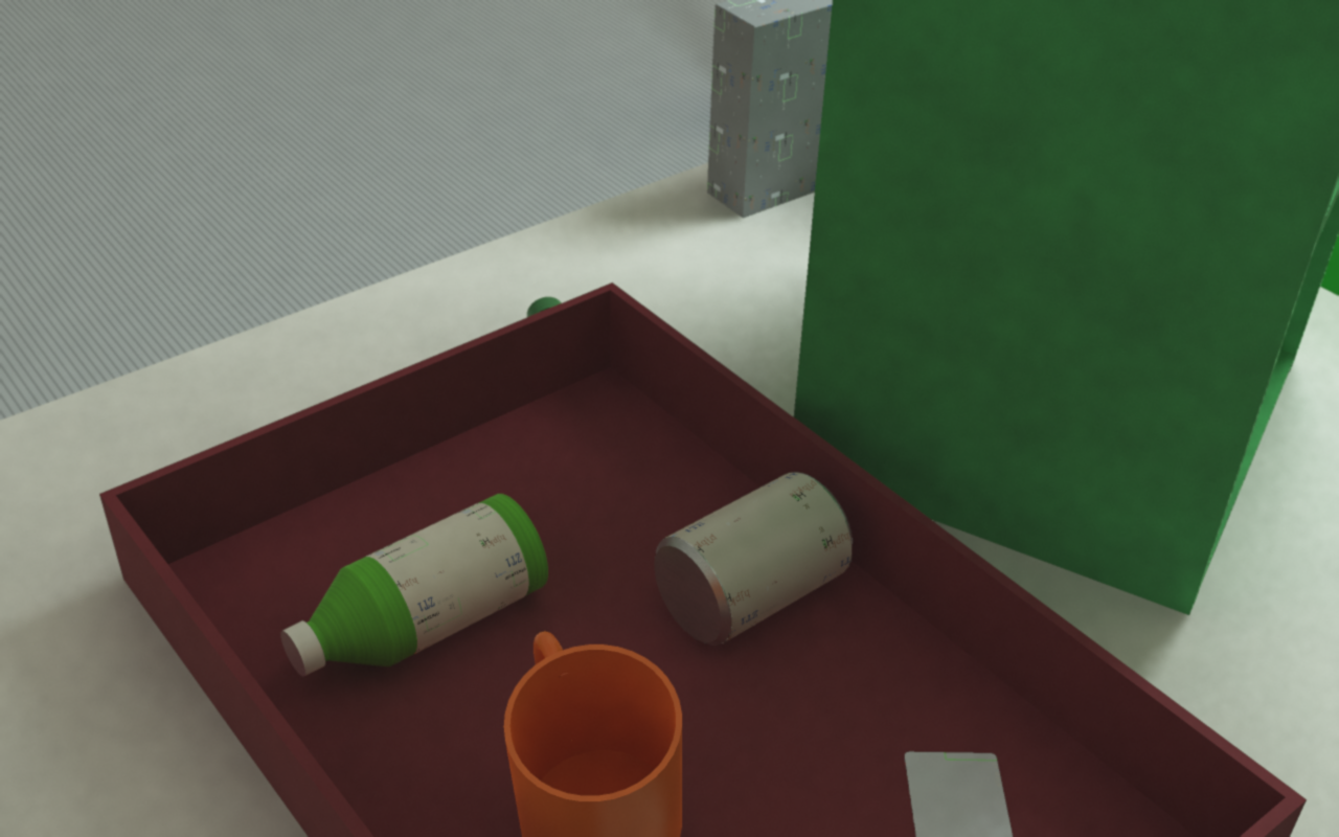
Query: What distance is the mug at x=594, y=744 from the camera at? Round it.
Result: 84 cm
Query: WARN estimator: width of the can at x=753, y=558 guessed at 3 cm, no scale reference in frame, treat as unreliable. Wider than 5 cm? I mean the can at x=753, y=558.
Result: Yes
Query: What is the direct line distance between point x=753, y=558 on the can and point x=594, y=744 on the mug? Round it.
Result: 16 cm
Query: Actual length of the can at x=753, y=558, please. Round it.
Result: 13 cm
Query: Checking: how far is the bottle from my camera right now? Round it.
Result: 91 cm
